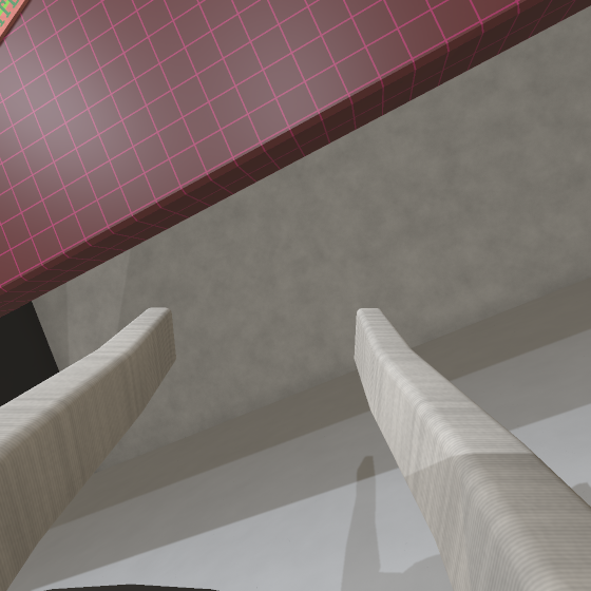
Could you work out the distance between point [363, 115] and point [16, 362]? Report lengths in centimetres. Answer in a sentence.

A straight line from point [363, 115] to point [16, 362] would be 123.6 cm long.

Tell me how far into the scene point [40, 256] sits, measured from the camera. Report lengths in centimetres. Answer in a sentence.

Point [40, 256] is at a depth of 17.4 cm.

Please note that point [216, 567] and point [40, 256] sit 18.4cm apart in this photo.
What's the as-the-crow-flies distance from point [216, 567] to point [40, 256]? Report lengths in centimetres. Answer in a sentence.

The vector from point [216, 567] to point [40, 256] has a length of 18.4 cm.

